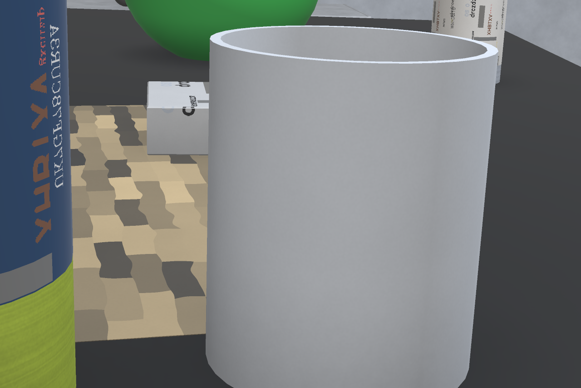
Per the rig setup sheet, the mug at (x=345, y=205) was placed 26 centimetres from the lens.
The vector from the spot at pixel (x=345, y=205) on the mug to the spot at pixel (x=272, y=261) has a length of 3 centimetres.
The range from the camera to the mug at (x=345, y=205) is 26 centimetres.
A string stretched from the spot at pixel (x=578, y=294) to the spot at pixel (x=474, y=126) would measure 13 centimetres.
